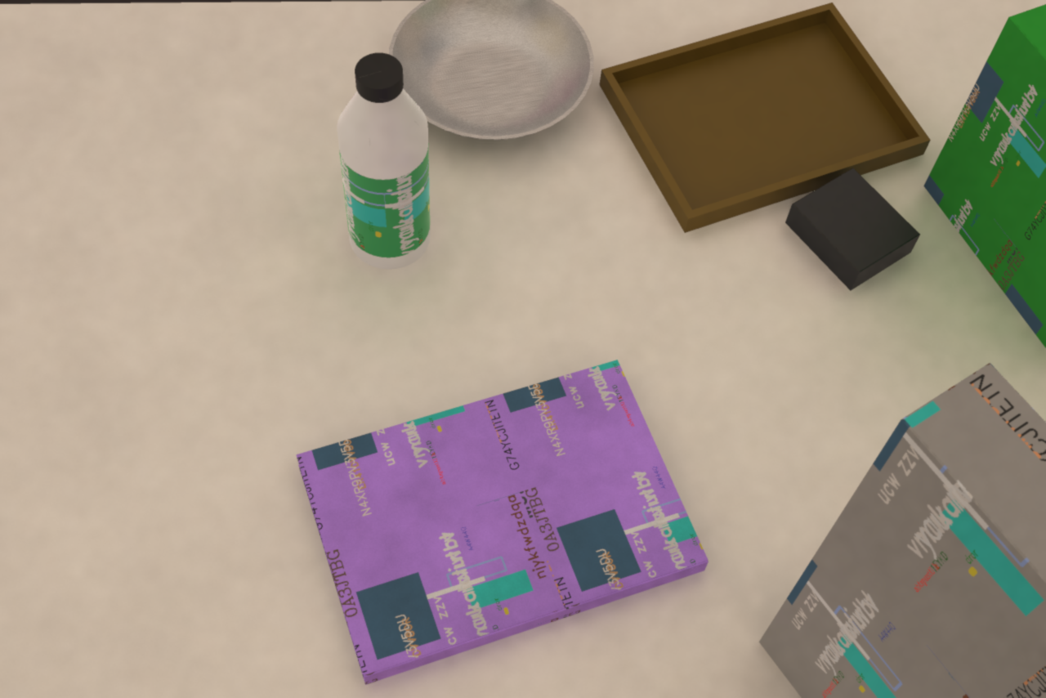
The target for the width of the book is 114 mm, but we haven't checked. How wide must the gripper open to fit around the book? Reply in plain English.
158 mm
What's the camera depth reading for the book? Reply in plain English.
Approximately 857 mm.
